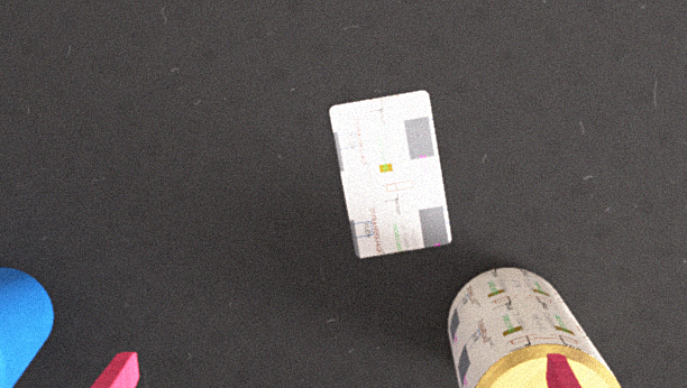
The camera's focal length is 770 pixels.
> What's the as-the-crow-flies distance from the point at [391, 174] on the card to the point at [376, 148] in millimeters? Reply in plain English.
It's about 16 millimeters.
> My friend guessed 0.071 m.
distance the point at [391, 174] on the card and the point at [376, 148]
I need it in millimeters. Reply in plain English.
That's roughly 16 millimeters.
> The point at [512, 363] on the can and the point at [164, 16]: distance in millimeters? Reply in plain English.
Just about 255 millimeters.
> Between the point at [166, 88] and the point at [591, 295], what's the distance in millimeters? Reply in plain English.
About 262 millimeters apart.
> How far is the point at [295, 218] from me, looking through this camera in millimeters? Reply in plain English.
Estimated at 432 millimeters.
